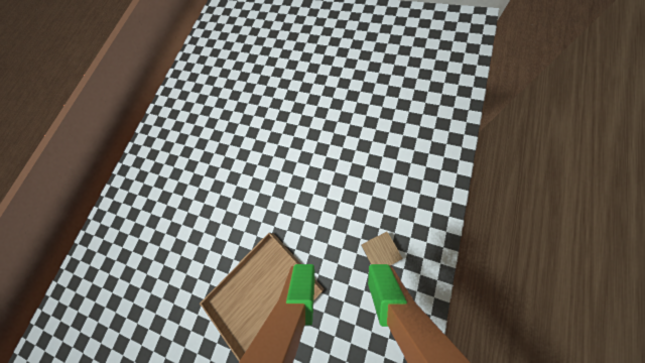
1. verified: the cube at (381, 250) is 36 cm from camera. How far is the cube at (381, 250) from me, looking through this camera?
According to the information above, 36 cm.
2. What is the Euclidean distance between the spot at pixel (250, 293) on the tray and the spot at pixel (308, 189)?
It comes to 21.6 cm.
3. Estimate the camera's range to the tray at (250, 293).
The depth is 41.3 cm.
